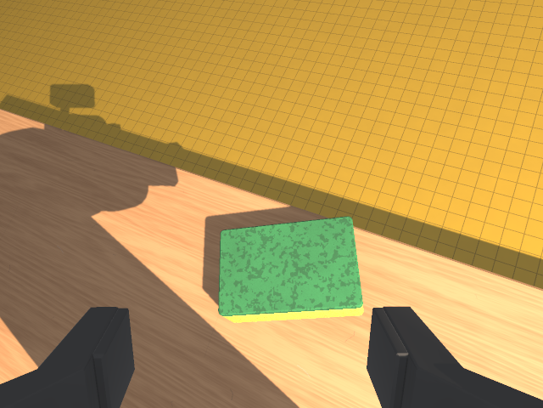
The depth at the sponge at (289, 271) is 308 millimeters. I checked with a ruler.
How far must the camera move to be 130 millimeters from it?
178 millimeters
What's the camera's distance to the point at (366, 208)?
1113 millimeters
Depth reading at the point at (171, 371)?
331 millimeters
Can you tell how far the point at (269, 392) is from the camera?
309 millimeters
